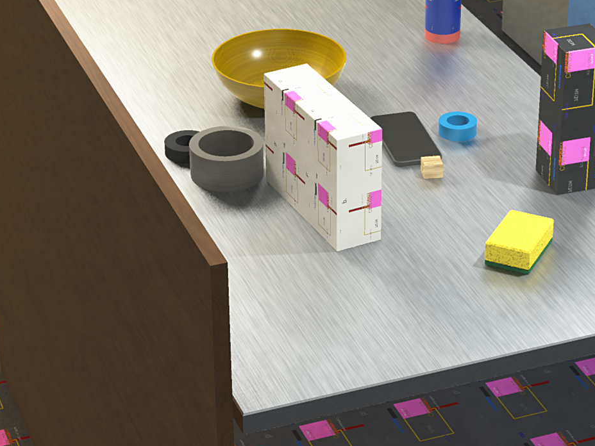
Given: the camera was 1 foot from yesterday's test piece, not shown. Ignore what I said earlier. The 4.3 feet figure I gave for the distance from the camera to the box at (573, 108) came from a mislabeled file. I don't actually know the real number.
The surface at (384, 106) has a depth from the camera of 9.5 feet.
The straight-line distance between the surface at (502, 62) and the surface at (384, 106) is 0.8 feet.
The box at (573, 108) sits 8.5 feet from the camera.
